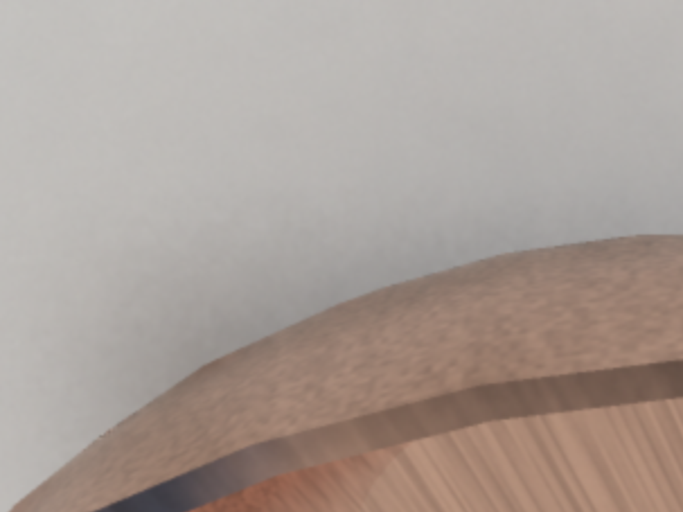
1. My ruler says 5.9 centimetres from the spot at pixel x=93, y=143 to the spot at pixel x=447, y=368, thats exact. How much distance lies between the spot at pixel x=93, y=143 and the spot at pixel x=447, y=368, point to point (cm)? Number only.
5.9
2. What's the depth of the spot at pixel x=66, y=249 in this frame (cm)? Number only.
11.9
